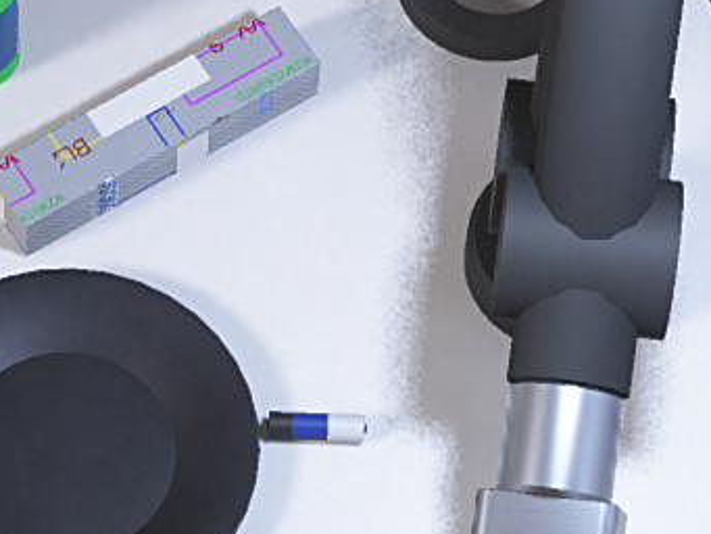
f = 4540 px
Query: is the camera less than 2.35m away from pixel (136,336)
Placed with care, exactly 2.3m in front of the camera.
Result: Yes
